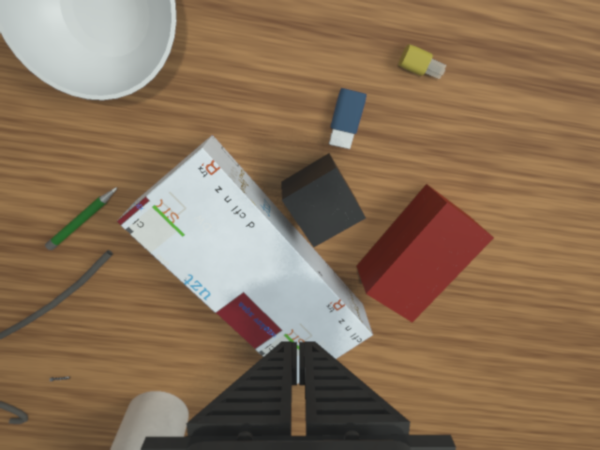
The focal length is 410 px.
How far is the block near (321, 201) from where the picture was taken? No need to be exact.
Somewhere near 34 centimetres.
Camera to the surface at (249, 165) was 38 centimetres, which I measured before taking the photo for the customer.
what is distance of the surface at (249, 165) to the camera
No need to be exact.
Depth: 38 centimetres.
